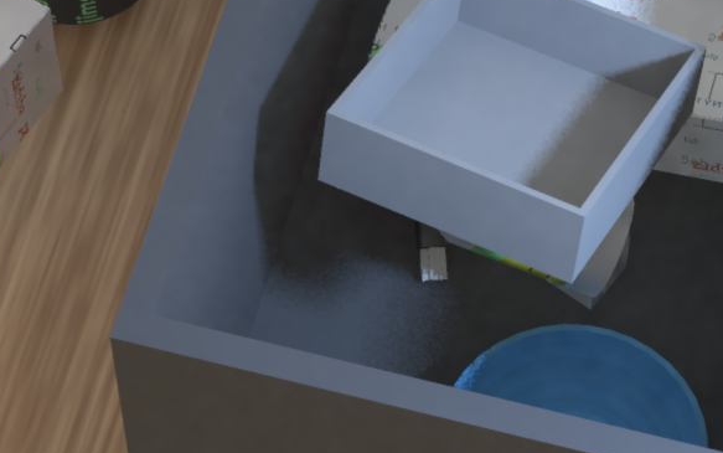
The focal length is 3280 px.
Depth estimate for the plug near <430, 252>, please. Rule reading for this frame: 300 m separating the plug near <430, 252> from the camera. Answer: That 300 m doesn't fit this picture. I'd estimate 1.54 m.
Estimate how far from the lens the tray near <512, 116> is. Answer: 1.44 m
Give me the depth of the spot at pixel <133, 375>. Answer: 1.31 m
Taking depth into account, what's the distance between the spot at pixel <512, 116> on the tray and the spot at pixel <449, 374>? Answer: 0.14 m
